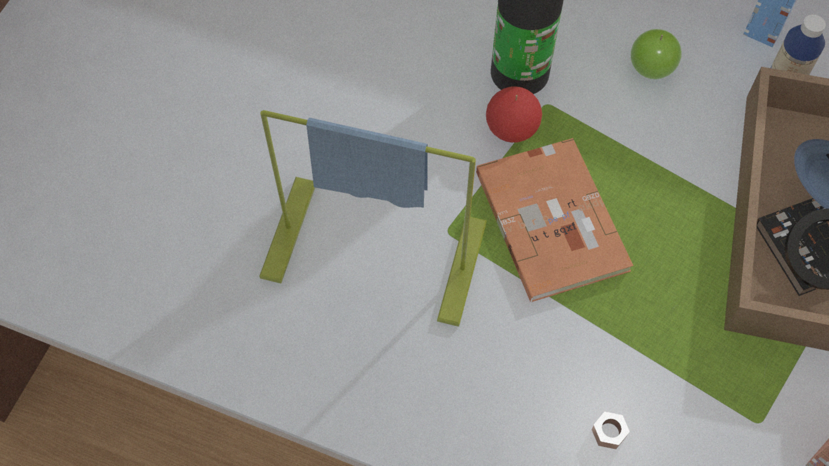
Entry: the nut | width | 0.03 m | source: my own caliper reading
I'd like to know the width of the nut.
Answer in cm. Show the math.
Real size: about 3.0 cm, as given
No estimate is needed, so the answer is 3.0 cm.
